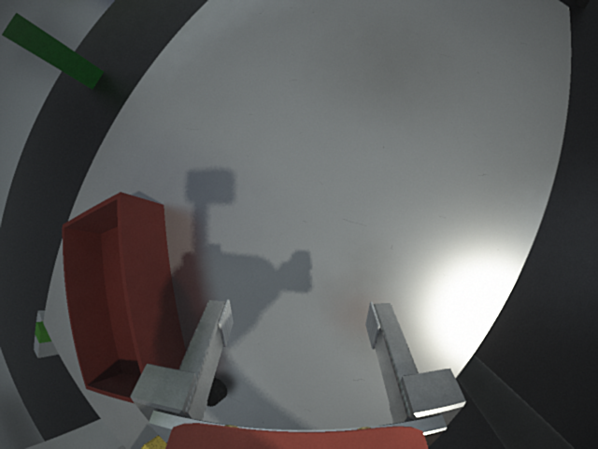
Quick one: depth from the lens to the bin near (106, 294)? 29.3cm.
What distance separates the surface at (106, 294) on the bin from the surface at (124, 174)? 16.7cm.
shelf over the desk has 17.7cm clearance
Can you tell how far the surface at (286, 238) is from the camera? 24.2cm.
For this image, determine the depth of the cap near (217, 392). 22.1cm.
